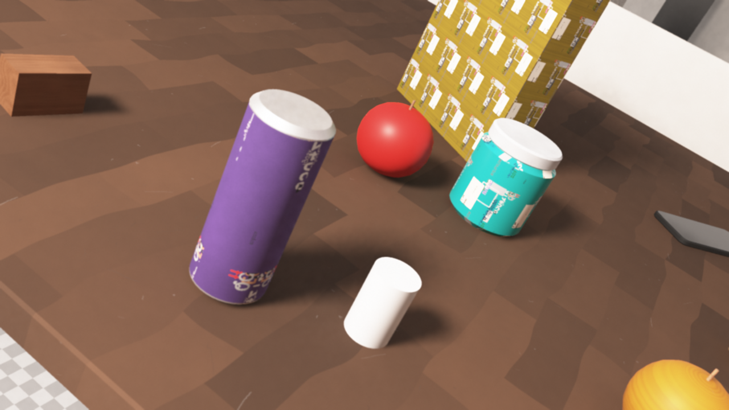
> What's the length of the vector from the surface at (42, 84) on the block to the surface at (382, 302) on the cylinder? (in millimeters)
About 307 mm.
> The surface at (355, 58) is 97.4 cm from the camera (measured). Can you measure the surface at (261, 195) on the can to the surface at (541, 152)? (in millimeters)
About 340 mm.
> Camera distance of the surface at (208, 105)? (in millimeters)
About 656 mm.
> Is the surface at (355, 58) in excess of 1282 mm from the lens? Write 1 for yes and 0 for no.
0
